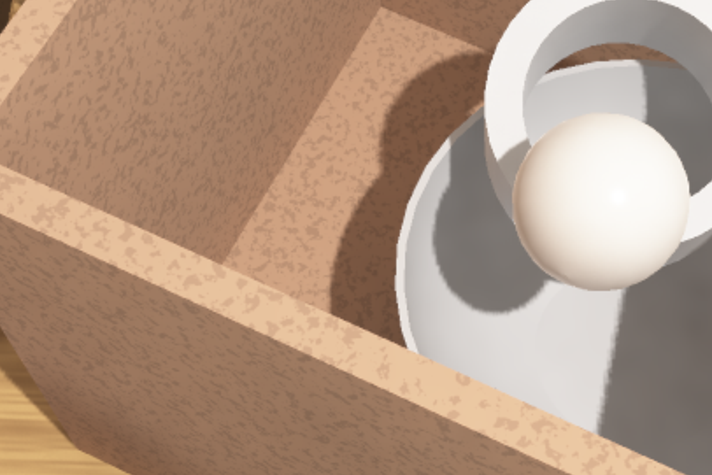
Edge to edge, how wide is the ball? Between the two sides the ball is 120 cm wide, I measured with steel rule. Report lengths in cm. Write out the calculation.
120 cm can't be right, so I'll go by the picture.
Depth: about 44.7 cm
Endpoints: (538, 264), (663, 139)
Apparent size = sqrt((663 - 538)^2 + (264 - 139)^2) = 177 px
Focal length: about 1440 px
Physical size = depth * apparent size / focal length = 44.7 * 177 / 1440 = 5.5 cm
